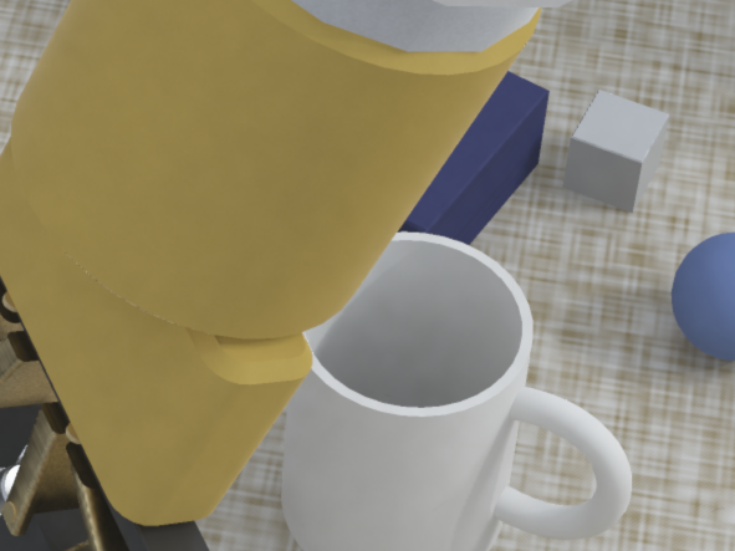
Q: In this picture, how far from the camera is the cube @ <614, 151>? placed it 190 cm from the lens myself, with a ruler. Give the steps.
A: Depth ≈ 190.0 cm (from the question)
No estimate is needed, so the answer is 190.0 cm.
